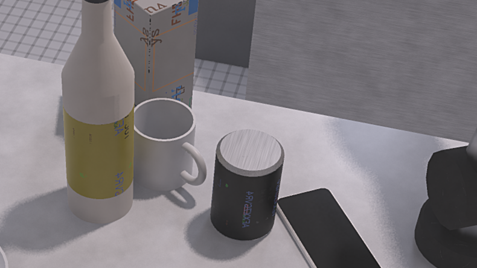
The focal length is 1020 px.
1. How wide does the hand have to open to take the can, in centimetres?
About 7.2 cm.
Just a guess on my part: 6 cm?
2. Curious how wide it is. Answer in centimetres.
About 7.2 cm.
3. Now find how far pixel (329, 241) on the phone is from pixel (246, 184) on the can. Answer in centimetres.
About 13.2 cm.
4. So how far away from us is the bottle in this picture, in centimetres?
About 105.2 cm.
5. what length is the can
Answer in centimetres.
About 12.5 cm.
